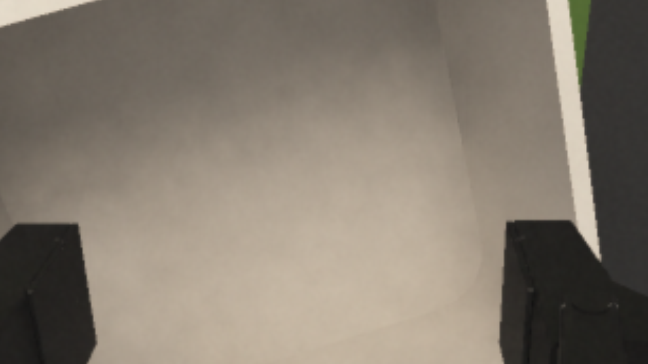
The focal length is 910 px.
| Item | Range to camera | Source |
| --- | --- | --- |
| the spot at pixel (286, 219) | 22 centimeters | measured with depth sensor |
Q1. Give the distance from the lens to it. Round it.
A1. I'll go with the given 22 centimeters.

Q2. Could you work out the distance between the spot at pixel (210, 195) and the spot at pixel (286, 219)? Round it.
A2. It comes to 2 centimeters.

